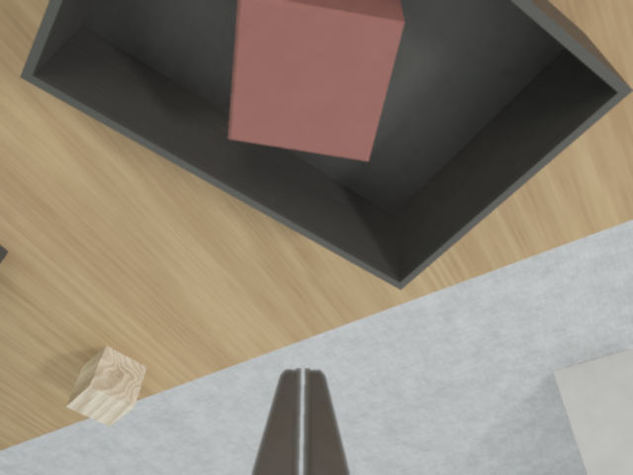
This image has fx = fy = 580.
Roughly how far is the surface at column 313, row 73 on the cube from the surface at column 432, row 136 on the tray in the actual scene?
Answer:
0.09 m
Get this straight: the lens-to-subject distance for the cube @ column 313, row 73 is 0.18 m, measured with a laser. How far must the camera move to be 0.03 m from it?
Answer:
0.15 m
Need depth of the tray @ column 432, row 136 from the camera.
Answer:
0.25 m
